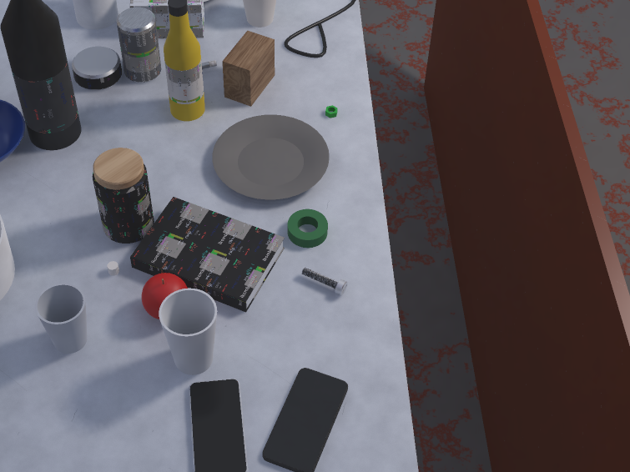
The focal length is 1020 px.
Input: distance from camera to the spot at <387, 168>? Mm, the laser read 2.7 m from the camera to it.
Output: 2.7 m.
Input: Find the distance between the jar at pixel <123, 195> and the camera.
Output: 1.47 m.
